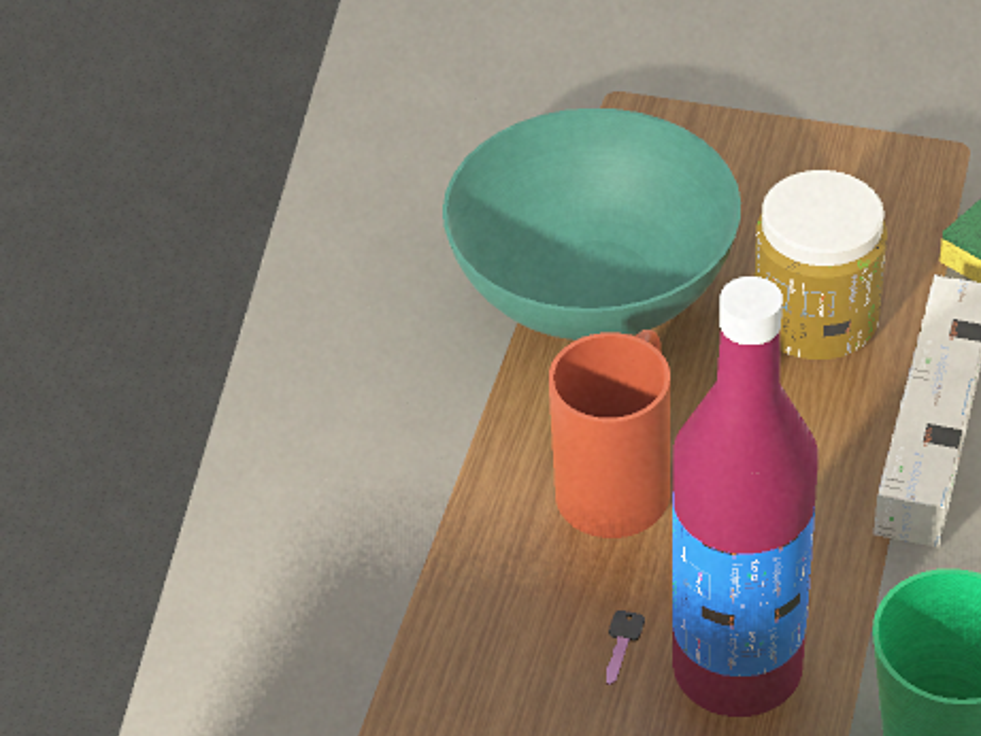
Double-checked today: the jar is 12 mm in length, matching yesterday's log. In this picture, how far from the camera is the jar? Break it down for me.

12 mm can't be right, so I'll go by the picture.
Real span ≈ 12.1 cm
Opposite edges: (821, 171), (821, 358)
Span in pixels = 358 - 171 = 187 px
Focal length ≈ 2240 px
Distance from the camera = focal length × real span / span in pixels = 2240 × 12.1 / 187 = 144.9 cm
